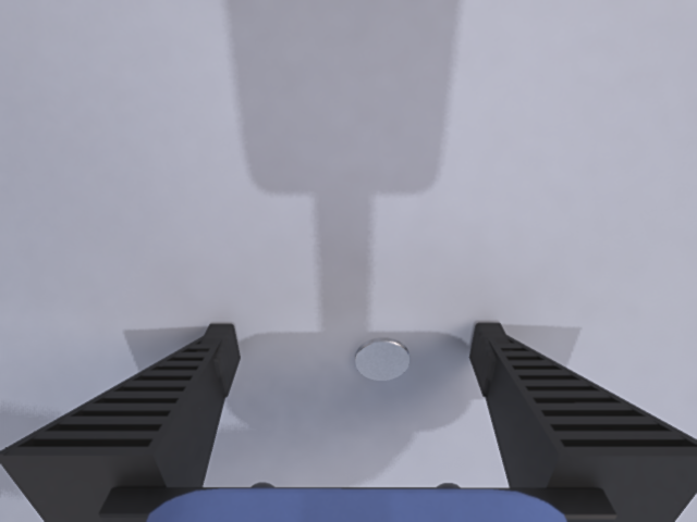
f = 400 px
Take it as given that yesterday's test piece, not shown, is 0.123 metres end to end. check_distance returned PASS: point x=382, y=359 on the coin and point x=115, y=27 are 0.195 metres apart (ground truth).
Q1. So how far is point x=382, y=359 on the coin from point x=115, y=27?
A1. 0.195 metres

